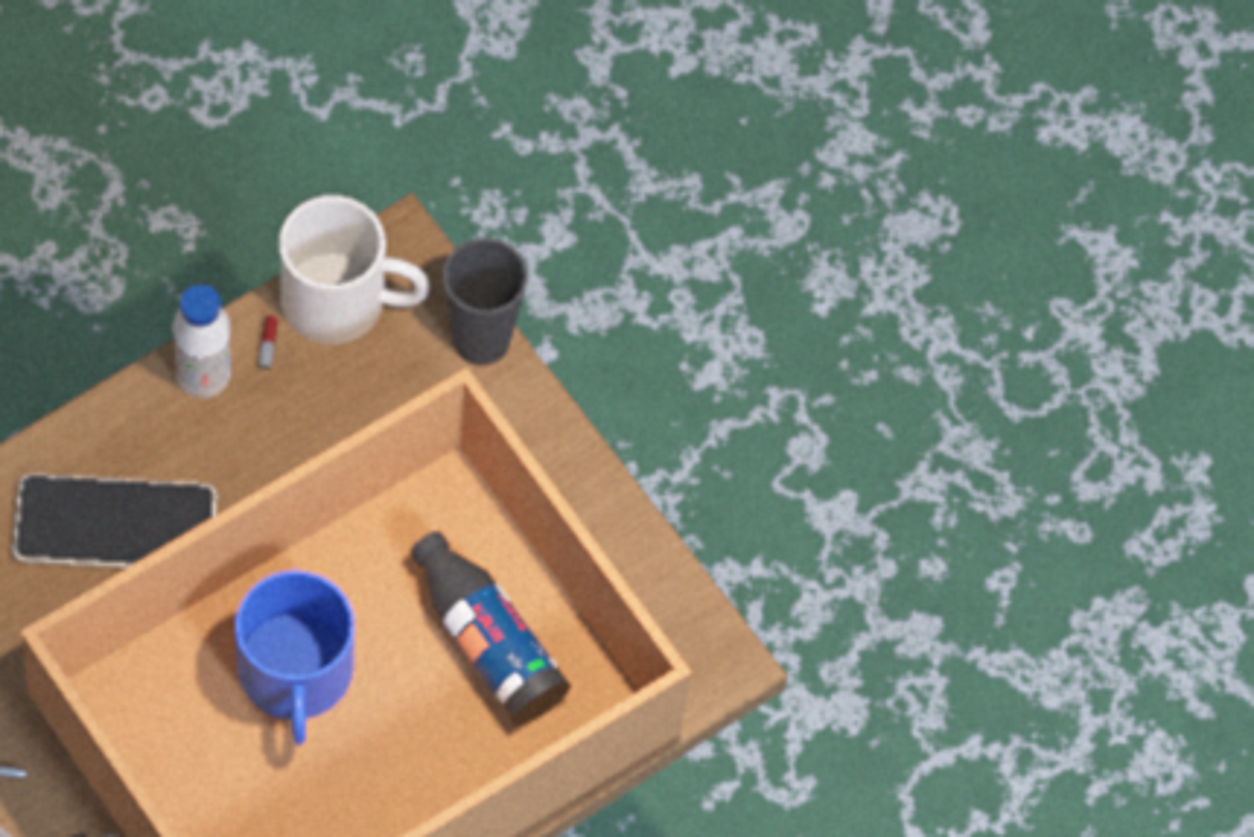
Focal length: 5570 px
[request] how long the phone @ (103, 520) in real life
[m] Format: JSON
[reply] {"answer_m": 0.14}
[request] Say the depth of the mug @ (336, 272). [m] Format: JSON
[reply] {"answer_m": 4.4}
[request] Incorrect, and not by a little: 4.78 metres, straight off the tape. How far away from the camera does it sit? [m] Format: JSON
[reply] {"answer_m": 4.78}
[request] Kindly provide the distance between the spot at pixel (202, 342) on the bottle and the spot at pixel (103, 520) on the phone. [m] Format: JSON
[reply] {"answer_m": 0.17}
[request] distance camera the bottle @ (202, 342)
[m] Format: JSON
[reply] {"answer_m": 4.65}
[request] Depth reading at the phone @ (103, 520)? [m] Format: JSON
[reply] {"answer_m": 4.68}
